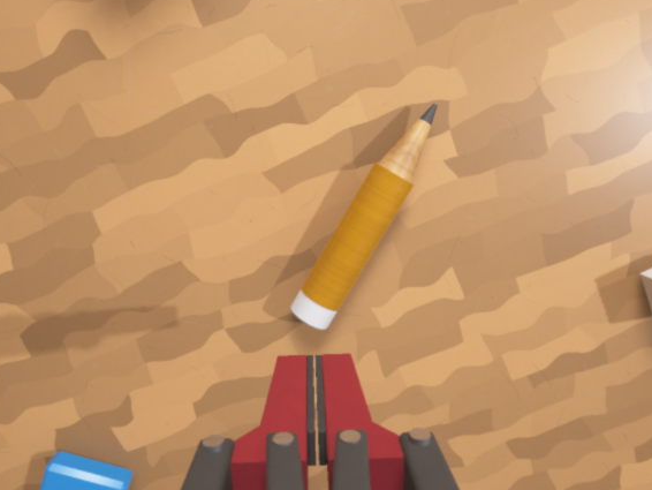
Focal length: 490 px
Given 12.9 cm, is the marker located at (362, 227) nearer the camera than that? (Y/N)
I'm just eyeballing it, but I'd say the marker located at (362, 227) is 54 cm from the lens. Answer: N
